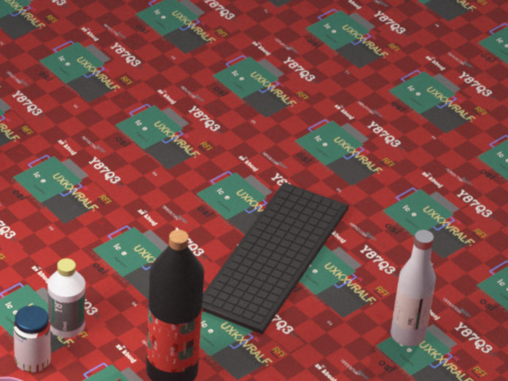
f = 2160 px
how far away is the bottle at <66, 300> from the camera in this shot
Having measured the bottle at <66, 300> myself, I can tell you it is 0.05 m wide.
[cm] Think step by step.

Physical span ≈ 5.0 cm (your figure)
Edges: (48, 297), (84, 297)
Span in the image = 84 − 48 = 36 px
Depth = focal length × physical span ÷ span in the image = 2160 × 5.0 ÷ 36 = 300.0 cm
